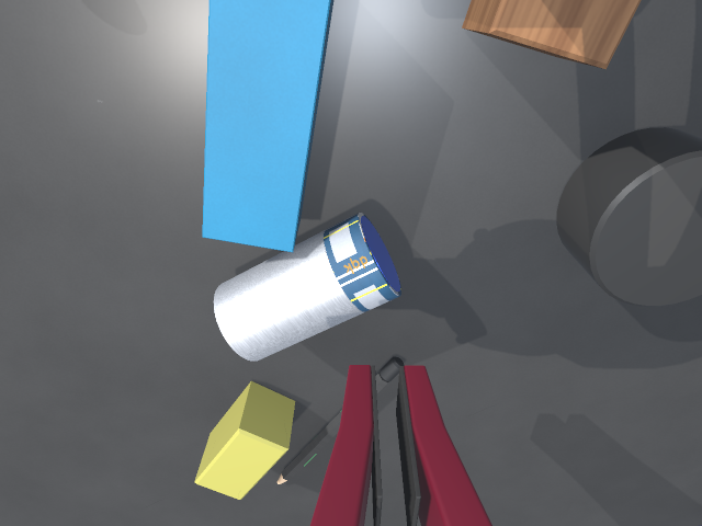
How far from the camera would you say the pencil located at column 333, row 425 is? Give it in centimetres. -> About 21.7 centimeters from the camera.
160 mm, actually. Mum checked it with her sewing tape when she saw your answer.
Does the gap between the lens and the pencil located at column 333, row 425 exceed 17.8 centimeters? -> no
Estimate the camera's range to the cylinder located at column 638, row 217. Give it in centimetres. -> 10 centimeters from the camera.
